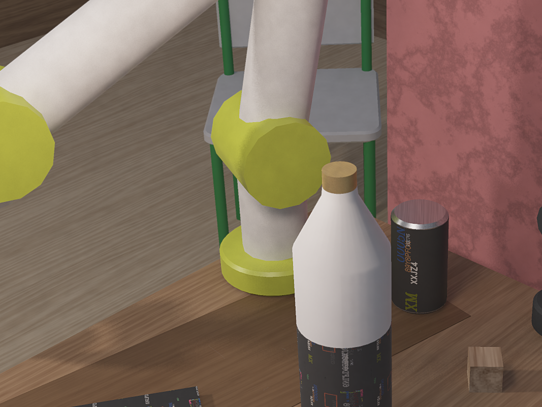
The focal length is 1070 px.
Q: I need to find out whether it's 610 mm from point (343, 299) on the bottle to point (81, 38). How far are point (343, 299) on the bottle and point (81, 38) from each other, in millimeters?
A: 386 mm.
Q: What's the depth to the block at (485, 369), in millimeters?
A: 1109 mm.
